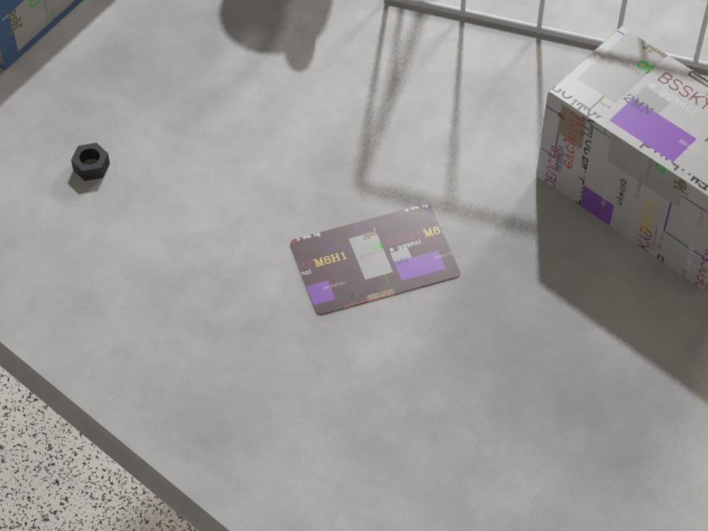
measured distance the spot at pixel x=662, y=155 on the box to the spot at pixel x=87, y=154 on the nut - 0.337 metres
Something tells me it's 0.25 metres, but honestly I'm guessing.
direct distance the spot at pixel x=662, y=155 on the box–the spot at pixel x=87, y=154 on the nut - 0.337 metres
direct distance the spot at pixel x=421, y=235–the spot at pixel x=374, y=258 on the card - 0.032 metres
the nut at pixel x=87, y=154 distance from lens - 1.047 metres
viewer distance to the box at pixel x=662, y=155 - 0.956 metres
